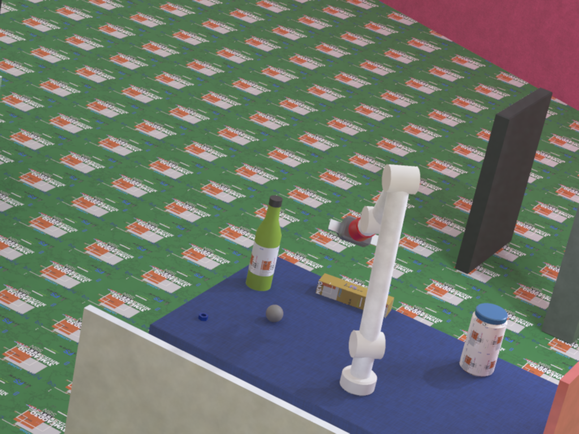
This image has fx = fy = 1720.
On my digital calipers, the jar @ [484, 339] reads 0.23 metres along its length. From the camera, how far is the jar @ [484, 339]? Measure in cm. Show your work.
Physical size = 23.0 cm, as given
Edge pixels: (473, 375), (494, 304)
Apparent size = sqrt((494 - 473)^2 + (375 - 304)^2) = 74 px
Depth = focal length * physical size / apparent size = 1720 * 23.0 / 74 = 534.6 cm
